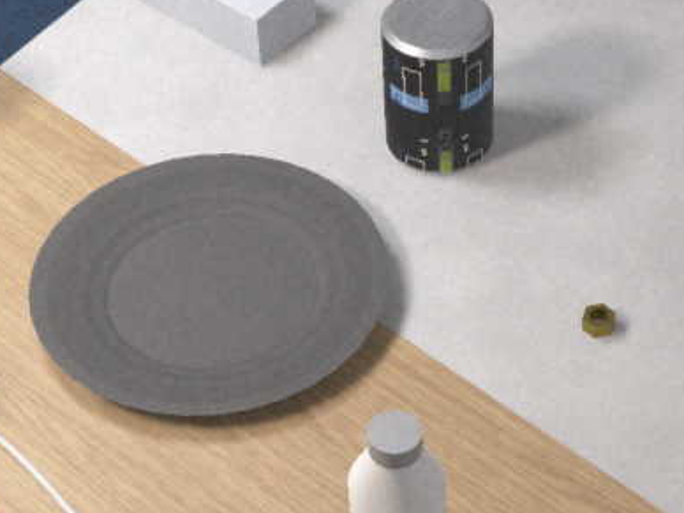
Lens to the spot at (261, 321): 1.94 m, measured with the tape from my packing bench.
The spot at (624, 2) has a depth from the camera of 2.22 m.
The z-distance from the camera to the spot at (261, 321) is 1.94 m.
